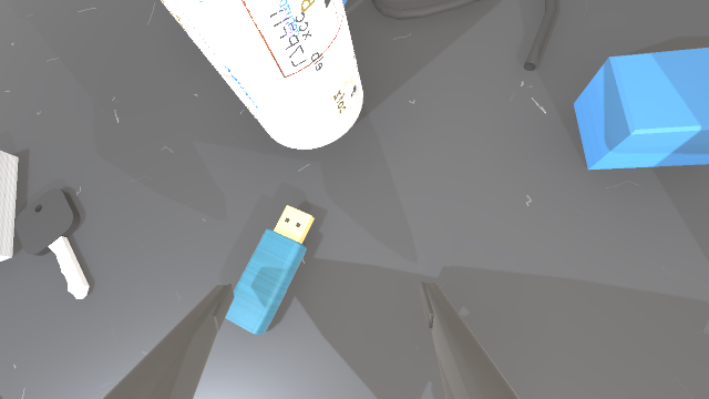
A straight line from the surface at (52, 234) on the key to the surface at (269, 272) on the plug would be 0.11 m long.
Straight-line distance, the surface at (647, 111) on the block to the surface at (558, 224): 0.05 m.
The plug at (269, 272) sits 0.13 m from the camera.
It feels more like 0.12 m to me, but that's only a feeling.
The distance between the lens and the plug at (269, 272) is 0.13 m.
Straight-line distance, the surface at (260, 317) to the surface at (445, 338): 0.07 m.
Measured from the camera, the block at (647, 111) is 0.11 m away.
